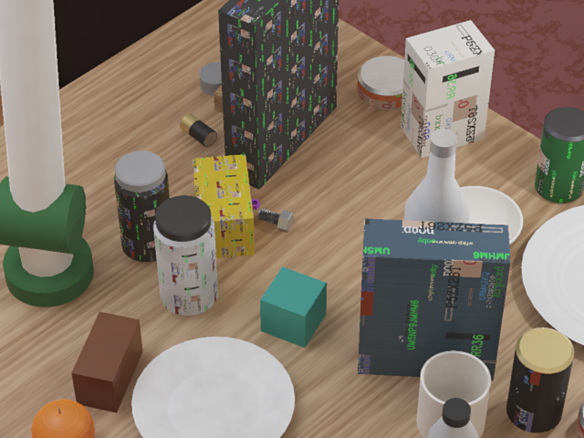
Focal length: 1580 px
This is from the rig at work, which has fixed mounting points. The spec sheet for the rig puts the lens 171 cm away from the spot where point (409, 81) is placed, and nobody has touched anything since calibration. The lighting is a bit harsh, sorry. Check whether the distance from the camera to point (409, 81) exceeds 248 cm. no
